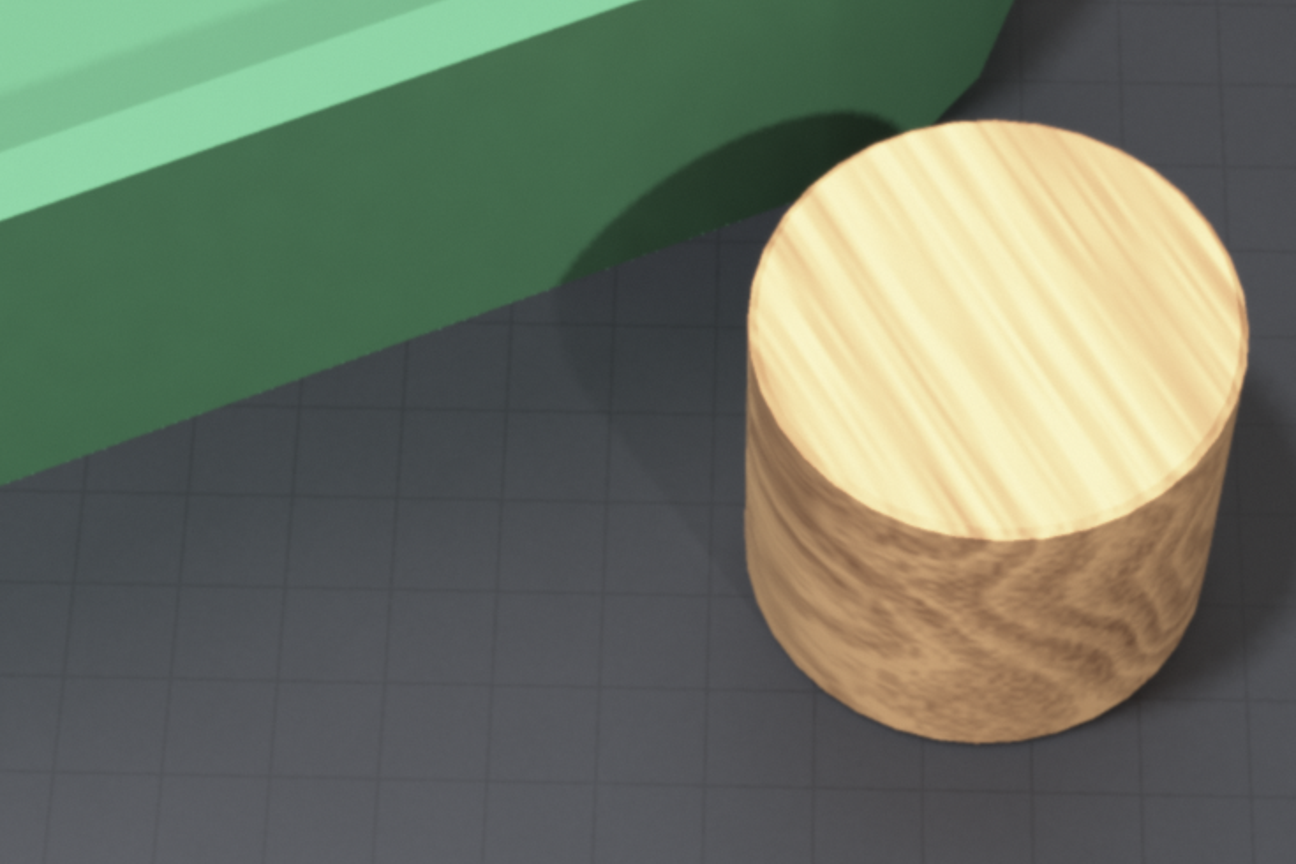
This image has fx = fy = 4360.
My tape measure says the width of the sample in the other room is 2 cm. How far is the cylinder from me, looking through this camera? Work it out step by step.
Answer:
Physical size ≈ 4.5 cm
Endpoints: (746, 427), (1231, 435)
Apparent size = √((1231 − 746)² + (435 − 427)²) = 485 px
Depth = focal length × physical size / apparent size = 4360 × 4.5 / 485 = 40.5 cm
